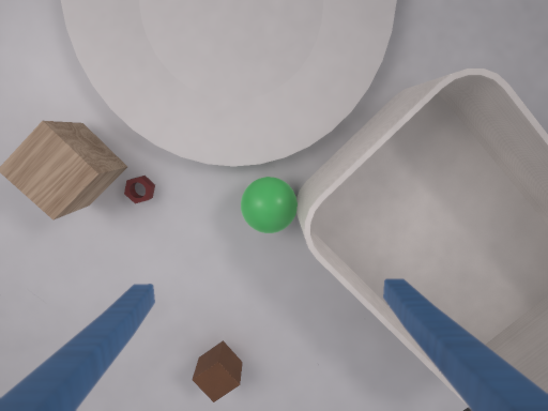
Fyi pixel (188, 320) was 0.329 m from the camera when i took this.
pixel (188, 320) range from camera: 0.329 m
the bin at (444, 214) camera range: 0.306 m
